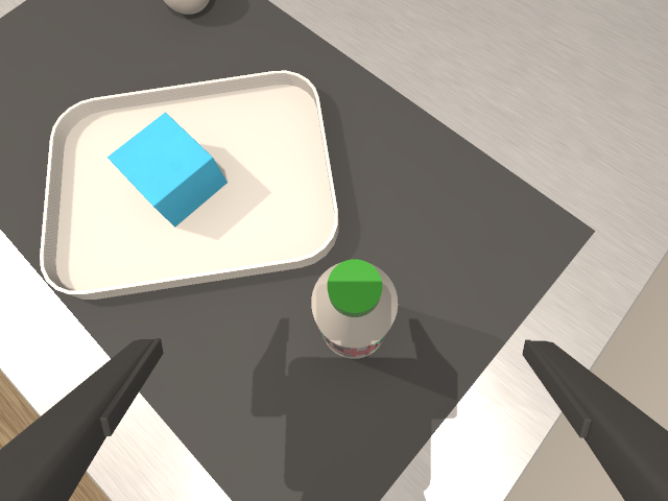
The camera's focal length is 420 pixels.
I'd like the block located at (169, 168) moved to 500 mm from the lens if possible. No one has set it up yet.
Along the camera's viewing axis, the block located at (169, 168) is 357 mm out.
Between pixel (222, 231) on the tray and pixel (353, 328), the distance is 189 mm.
